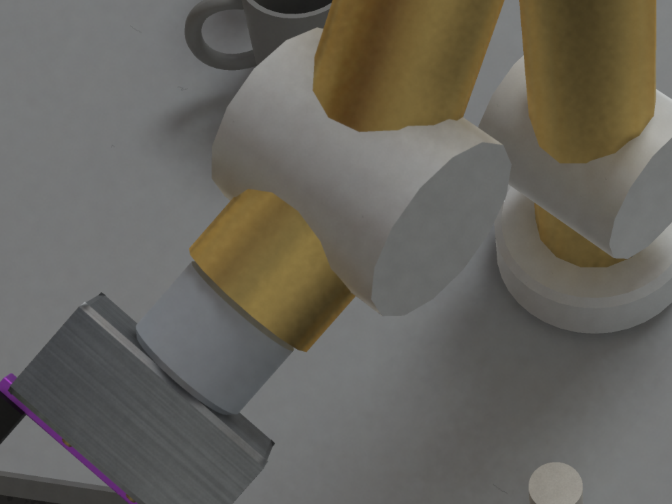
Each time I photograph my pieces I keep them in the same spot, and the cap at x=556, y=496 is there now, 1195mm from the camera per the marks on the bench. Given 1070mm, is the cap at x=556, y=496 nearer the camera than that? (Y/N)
N
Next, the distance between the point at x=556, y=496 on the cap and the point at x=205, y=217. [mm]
311mm
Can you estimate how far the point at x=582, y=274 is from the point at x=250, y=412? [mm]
217mm
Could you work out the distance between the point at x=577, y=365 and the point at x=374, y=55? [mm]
421mm
